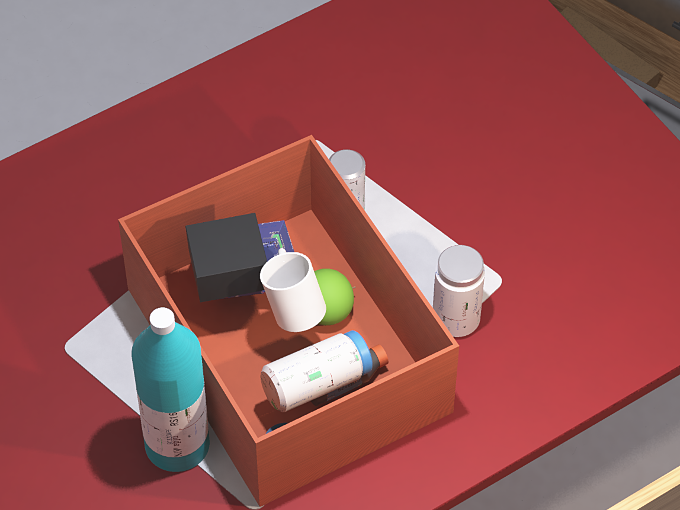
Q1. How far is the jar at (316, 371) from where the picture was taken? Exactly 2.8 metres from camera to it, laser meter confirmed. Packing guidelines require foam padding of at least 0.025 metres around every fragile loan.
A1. 2.8 metres.

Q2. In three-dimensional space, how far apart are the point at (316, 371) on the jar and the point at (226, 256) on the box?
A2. 0.2 metres.

